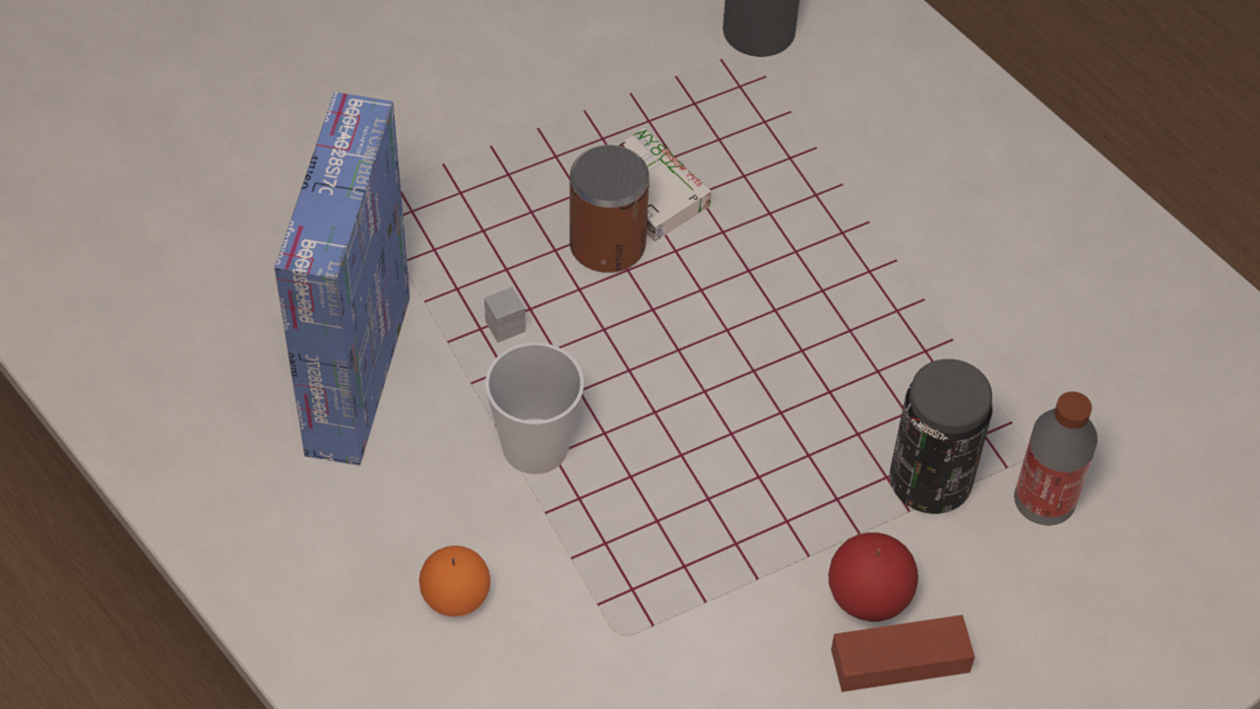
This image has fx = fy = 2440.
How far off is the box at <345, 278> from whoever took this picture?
around 200 cm
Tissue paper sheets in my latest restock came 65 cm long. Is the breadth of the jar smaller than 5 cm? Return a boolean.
false
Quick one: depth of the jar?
around 209 cm
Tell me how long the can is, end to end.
around 12 cm
